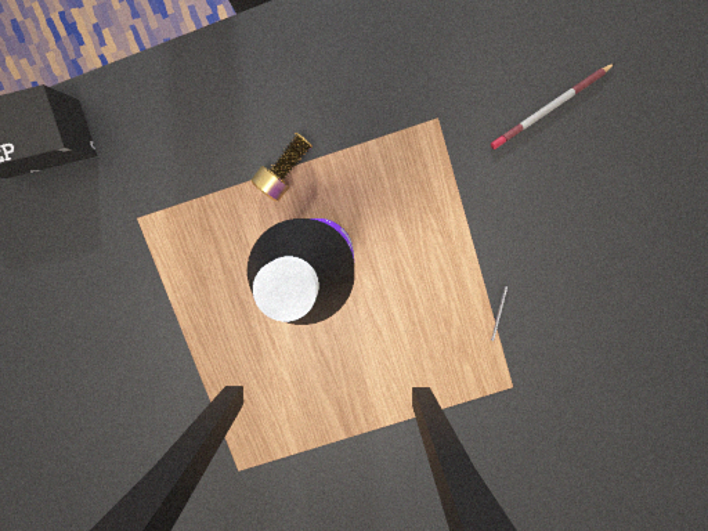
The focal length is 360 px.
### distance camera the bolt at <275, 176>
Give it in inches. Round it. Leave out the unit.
13

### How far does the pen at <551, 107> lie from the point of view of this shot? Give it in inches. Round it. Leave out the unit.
13

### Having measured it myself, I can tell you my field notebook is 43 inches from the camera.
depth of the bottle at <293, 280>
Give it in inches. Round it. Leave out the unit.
7

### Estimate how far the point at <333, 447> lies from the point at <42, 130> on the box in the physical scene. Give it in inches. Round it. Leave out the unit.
16

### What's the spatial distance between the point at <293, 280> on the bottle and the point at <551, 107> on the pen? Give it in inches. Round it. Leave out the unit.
12

